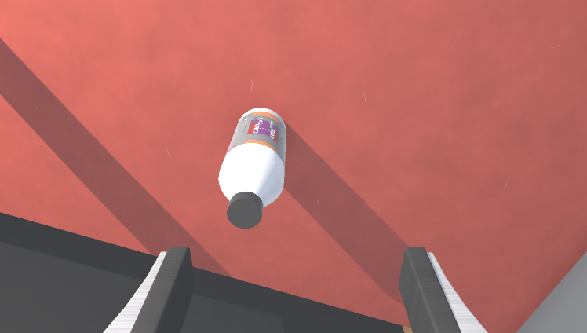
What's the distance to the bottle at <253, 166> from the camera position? 35.6 centimetres
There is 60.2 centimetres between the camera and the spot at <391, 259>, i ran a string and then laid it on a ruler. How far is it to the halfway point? 30.1 centimetres
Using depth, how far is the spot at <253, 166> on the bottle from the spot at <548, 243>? 51.3 centimetres
